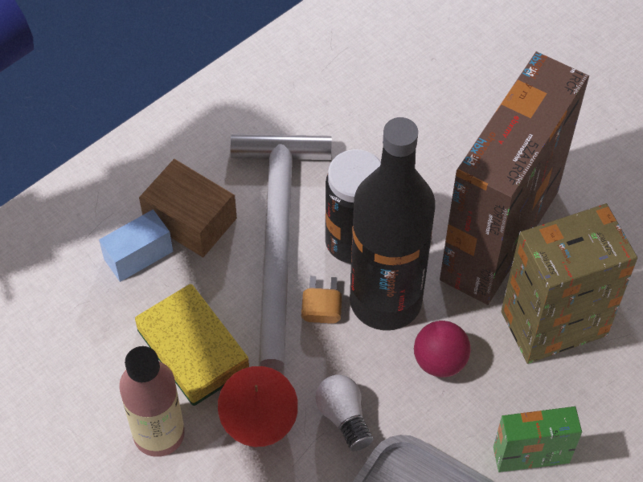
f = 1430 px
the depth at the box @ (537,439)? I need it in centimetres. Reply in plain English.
Maybe 132.5 cm.
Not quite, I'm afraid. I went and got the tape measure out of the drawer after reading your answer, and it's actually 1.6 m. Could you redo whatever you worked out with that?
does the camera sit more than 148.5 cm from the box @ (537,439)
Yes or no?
yes
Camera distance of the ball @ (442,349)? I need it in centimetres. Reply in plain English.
Depth: 168.5 cm.
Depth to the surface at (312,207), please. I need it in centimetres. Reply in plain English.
186.2 cm from the camera.
